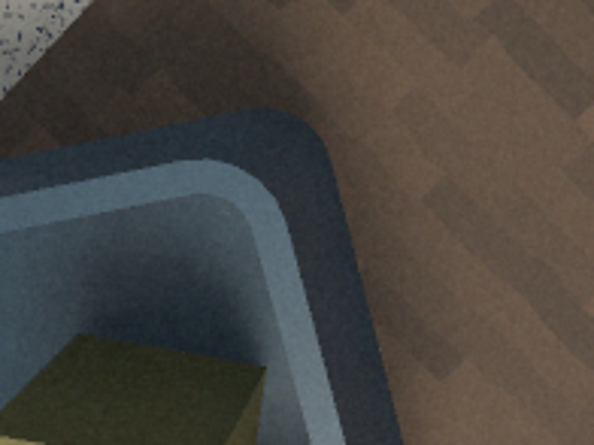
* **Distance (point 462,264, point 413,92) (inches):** 1.6
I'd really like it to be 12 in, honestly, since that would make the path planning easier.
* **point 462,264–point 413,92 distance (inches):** 1.6
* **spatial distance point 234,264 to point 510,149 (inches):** 2.5
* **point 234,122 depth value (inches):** 8.2
